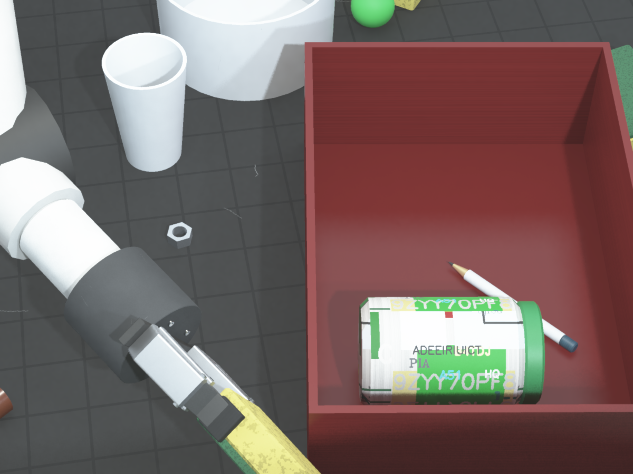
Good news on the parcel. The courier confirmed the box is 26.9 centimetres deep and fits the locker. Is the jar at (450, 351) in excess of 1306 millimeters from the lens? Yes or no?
no
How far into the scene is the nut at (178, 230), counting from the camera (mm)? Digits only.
1263
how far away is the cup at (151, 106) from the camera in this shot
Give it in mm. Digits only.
1244
